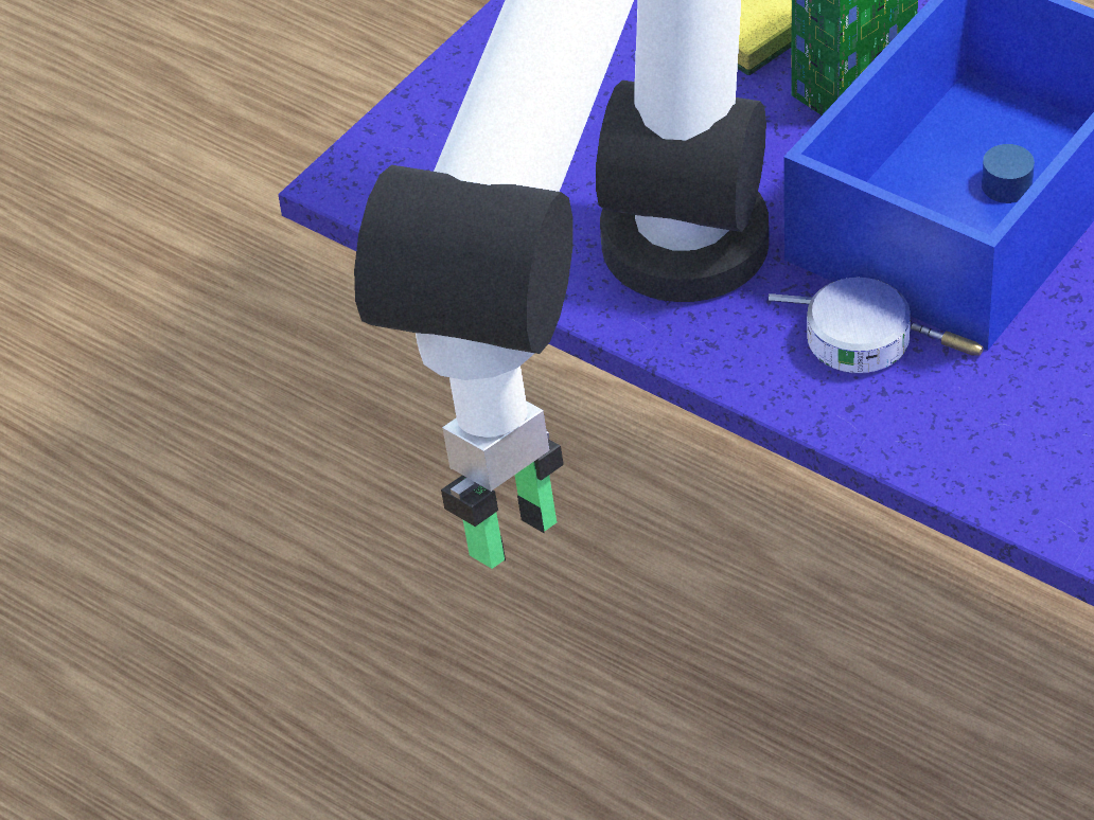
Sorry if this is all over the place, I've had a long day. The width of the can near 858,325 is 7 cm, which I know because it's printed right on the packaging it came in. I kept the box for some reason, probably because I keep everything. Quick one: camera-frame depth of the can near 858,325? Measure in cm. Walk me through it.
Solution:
Physical size = 7.0 cm, as given
Edges: (807, 325), (909, 325)
Apparent size = 909 − 807 = 102 px
Focal length ≈ 3080 px
Depth = focal length × physical size / apparent size = 3080 × 7.0 / 102 = 211.4 cm
